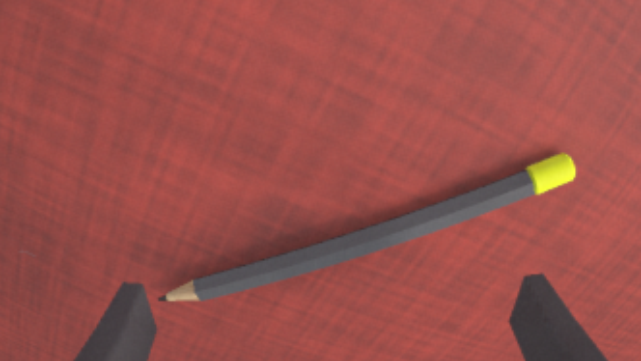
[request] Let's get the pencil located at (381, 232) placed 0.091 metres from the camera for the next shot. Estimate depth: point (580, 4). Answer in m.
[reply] Seen from the camera, point (580, 4) lies at a depth of 0.113 metres.
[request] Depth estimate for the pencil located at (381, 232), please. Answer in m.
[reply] The pencil located at (381, 232) has a depth from the camera of 0.142 metres.
